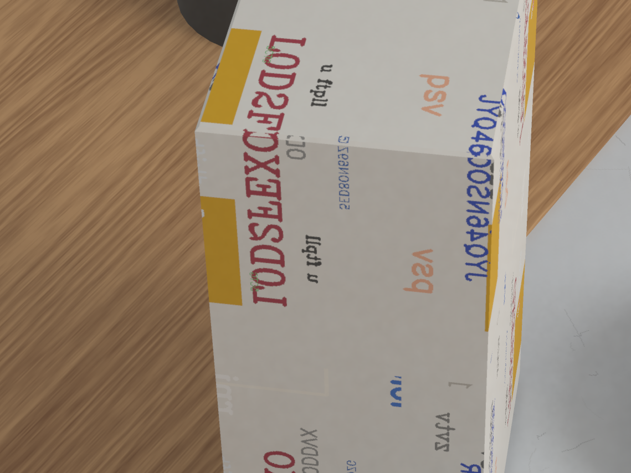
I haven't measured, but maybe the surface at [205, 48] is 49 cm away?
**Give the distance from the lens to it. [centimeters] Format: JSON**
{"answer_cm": 78.1}

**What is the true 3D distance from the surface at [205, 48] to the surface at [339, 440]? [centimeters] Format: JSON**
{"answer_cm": 26.2}

